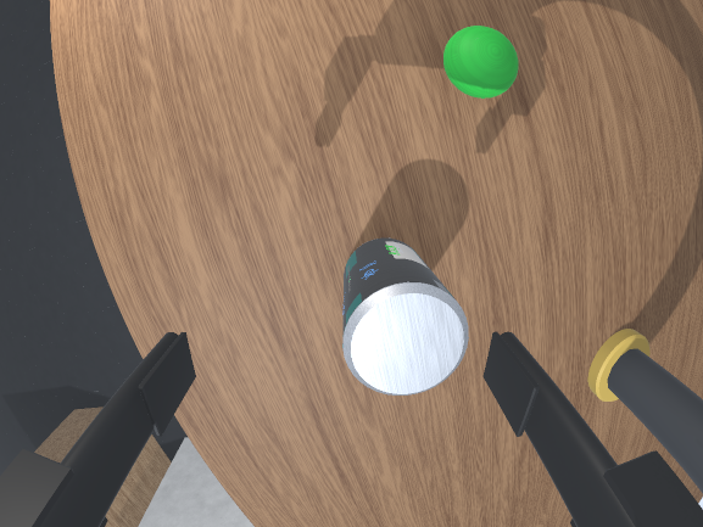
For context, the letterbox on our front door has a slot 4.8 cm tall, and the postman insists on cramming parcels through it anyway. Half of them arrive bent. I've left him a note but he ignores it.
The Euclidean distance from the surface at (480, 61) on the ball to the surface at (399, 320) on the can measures 17.6 cm.
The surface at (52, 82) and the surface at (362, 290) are 166.3 cm apart.
